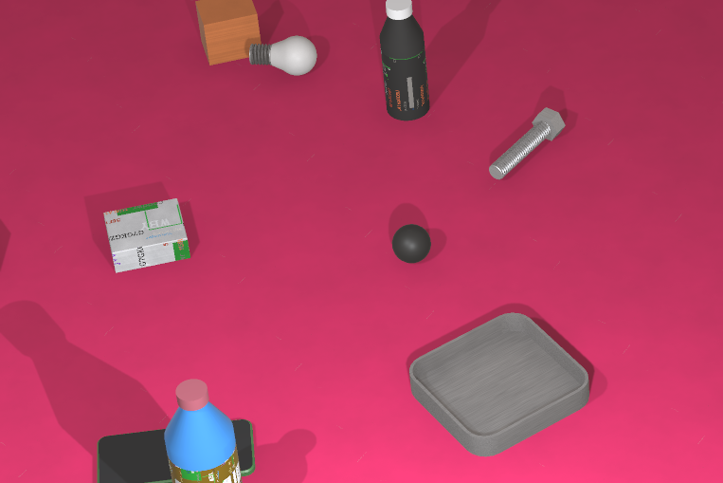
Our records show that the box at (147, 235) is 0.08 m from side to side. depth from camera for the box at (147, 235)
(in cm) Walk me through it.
Physical span ≈ 8.0 cm (given)
Opposite edges: (109, 242), (184, 227)
Apparent span = sqrt((184 - 109)^2 + (242 - 227)^2) = 76 px
Focal length ≈ 2720 px
Distance from the camera = focal length * physical span / apparent span = 2720 * 8.0 / 76 = 286.3 cm
